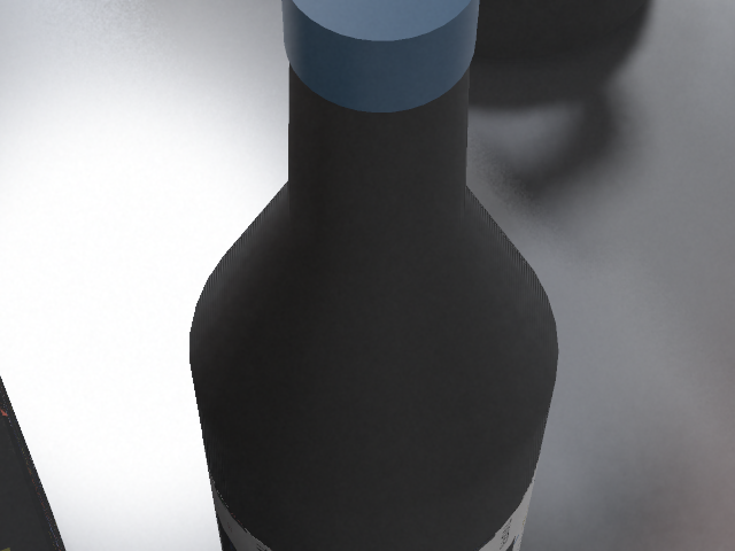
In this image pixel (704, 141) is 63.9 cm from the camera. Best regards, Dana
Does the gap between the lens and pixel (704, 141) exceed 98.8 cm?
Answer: No.
